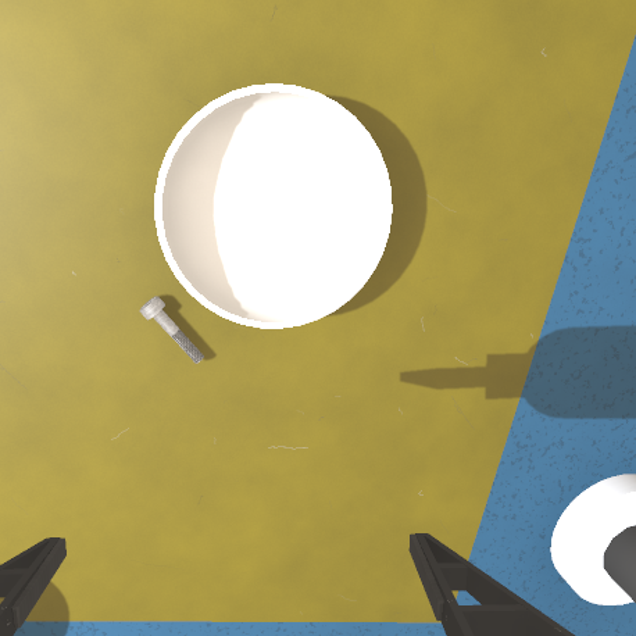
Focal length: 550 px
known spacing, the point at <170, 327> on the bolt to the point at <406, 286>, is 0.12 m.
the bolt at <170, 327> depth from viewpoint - 0.26 m
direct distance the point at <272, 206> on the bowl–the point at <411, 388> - 0.12 m
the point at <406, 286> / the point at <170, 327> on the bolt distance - 0.12 m
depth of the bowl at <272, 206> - 0.25 m
